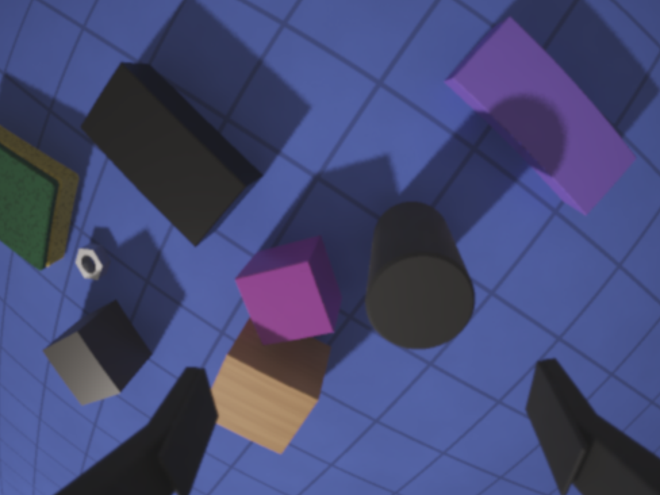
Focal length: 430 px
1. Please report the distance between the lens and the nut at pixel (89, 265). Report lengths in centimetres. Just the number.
24.4
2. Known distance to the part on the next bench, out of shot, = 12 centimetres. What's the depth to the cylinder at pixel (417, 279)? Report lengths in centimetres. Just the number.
14.2
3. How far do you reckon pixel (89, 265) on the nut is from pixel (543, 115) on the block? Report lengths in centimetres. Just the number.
26.5
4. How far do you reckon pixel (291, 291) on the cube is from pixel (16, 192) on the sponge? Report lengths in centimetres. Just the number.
18
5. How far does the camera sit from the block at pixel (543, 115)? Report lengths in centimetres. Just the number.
15.7
